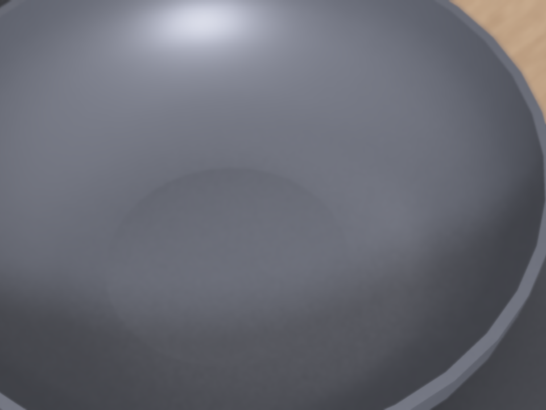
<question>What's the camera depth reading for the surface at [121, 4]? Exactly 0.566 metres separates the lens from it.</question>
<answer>0.566 metres.</answer>
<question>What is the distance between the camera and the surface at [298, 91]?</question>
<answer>0.575 metres.</answer>
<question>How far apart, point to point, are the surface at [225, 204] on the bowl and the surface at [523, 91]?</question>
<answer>0.131 metres.</answer>
